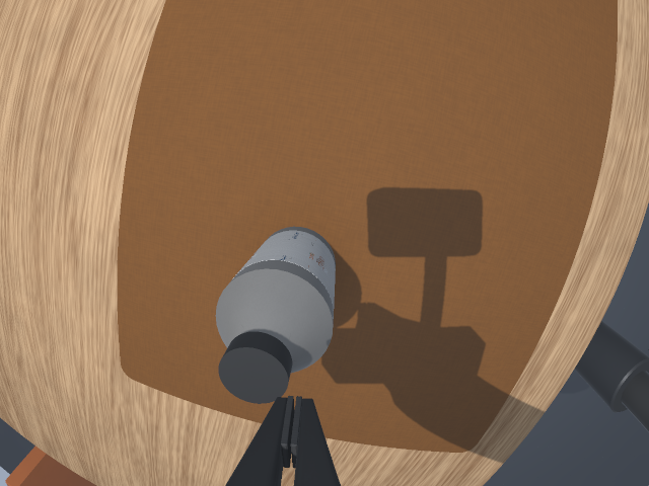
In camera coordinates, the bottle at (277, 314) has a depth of 15 centimetres.
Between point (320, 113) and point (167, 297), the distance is 21 centimetres.
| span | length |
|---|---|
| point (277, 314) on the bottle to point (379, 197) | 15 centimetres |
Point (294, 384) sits 32 centimetres from the camera.
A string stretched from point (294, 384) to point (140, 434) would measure 26 centimetres.
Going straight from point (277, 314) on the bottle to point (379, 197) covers 15 centimetres.
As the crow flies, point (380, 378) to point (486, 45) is 33 centimetres.
